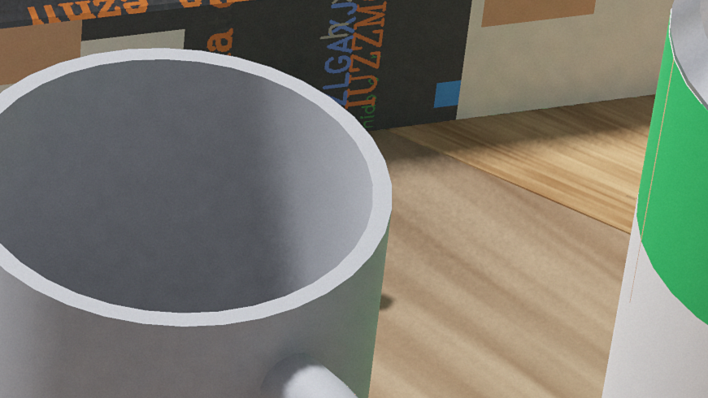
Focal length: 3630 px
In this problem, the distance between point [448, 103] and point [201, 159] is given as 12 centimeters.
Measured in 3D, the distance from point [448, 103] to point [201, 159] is 12 centimeters.
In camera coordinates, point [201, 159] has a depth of 65.4 centimeters.
